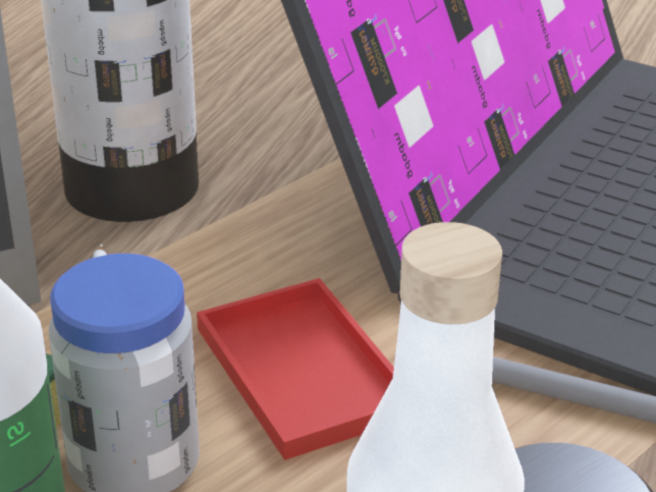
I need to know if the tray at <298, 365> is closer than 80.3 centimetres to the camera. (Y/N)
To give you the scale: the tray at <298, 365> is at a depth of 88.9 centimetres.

N

